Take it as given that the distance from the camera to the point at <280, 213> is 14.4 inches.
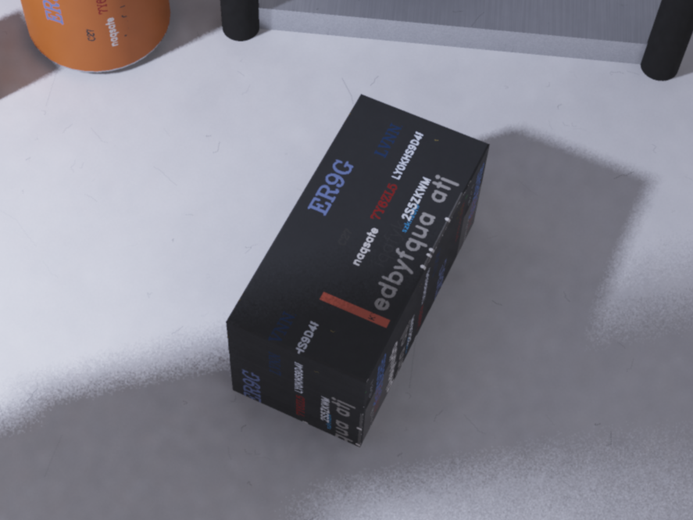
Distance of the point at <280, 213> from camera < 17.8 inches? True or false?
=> True
